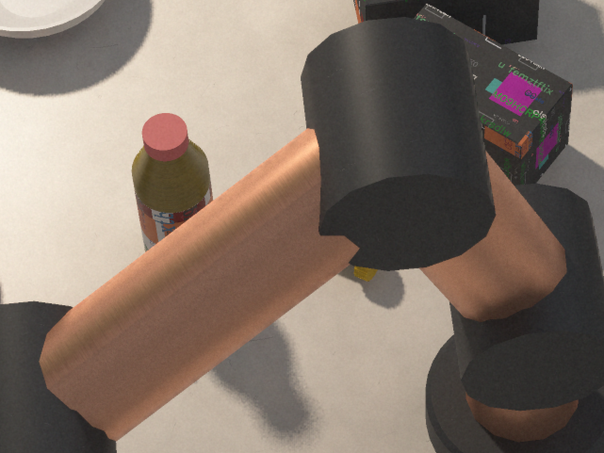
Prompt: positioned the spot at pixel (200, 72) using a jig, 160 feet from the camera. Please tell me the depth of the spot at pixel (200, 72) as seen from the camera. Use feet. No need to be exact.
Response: It looks closer to 6 feet, so I'd double-check that 160 feet.

